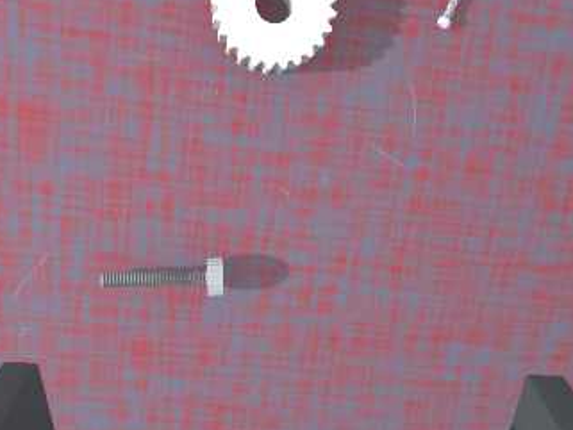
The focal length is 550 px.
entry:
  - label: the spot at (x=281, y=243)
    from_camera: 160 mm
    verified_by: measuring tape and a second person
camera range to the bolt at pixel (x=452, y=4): 155 mm.
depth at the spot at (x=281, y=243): 160 mm.
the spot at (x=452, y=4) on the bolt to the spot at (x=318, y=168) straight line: 55 mm.
